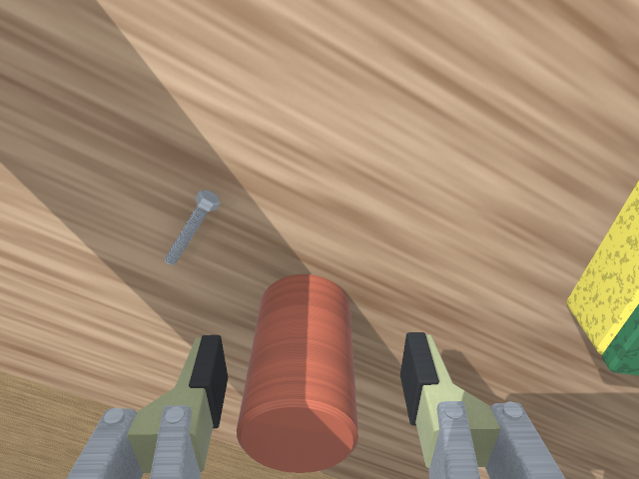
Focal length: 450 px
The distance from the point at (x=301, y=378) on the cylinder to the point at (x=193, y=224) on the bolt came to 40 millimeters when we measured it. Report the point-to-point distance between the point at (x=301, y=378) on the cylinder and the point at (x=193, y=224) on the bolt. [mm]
40 millimeters
